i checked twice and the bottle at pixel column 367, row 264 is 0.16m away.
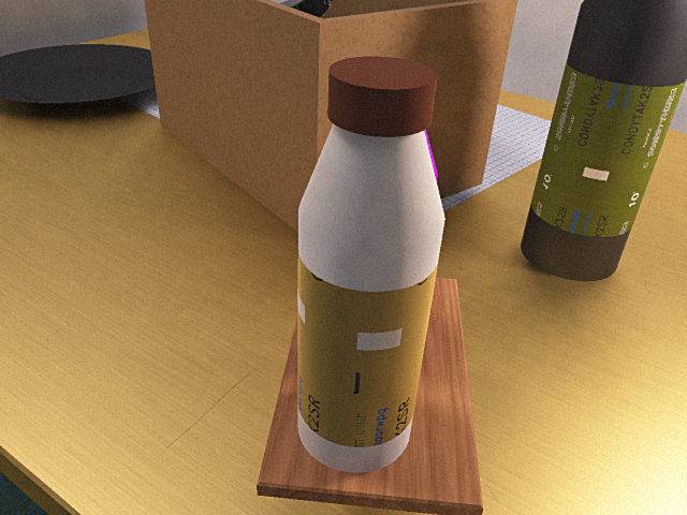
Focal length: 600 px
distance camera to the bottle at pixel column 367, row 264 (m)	0.16
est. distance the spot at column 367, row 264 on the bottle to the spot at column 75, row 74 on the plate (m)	0.698
